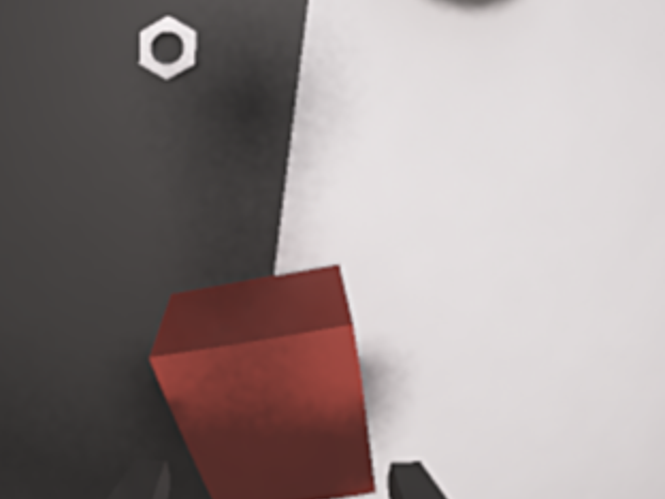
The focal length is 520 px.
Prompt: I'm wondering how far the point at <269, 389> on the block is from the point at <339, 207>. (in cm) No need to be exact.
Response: 6

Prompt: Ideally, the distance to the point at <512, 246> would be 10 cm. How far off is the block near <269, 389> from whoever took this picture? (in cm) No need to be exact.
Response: 15

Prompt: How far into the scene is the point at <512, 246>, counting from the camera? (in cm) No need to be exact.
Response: 19

